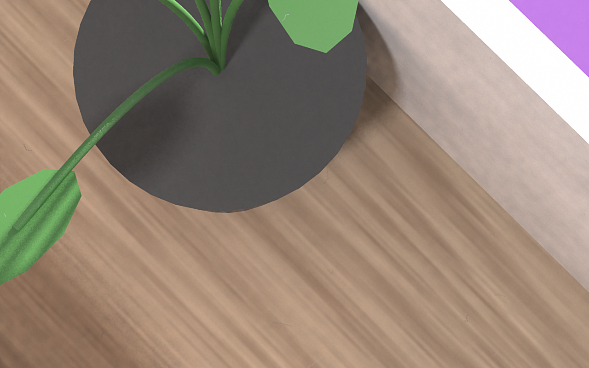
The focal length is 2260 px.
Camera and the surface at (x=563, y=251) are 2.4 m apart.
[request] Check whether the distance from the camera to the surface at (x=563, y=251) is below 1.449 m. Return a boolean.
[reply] False
